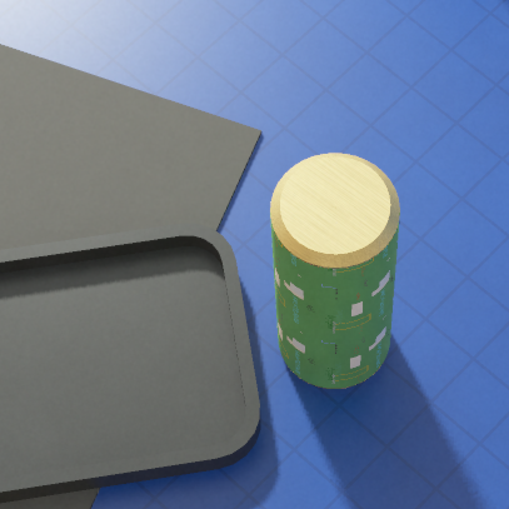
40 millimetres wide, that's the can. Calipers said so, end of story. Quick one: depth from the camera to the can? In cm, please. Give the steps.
Real size ≈ 4.0 cm (given)
Edge pixels: (274, 270), (394, 270)
Size in pixels = 394 - 274 = 120 px
Focal length ≈ 1800 px
Depth = focal length · real size / size in pixels = 1800 · 4.0 / 120 = 60.0 cm
